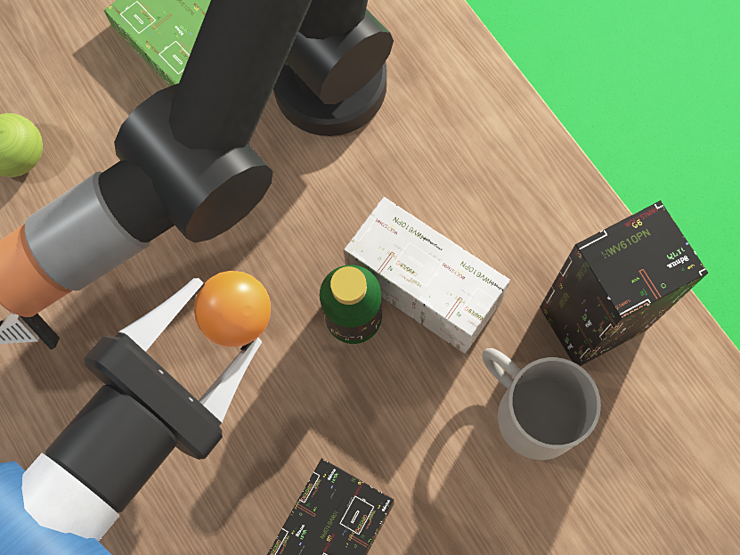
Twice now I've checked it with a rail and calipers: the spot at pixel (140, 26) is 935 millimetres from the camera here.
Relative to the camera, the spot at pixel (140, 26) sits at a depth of 935 millimetres.
